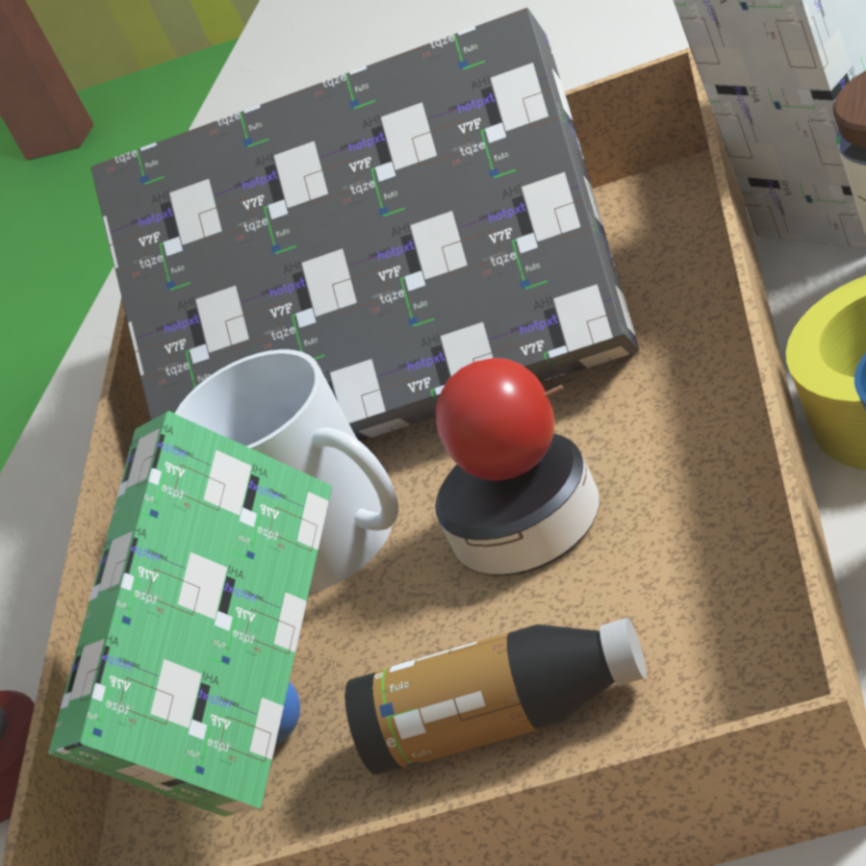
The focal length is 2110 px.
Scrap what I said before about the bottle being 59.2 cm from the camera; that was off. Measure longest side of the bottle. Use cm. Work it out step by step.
Distance from the camera ≈ 100.9 cm
Endpoints: (350, 731), (640, 647)
Apparent size = sqrt((640 - 350)^2 + (731 - 647)^2) = 302 px
Actual size = distance from the camera * apparent size / focal length = 100.9 * 302 / 2110 = 14.4 cm
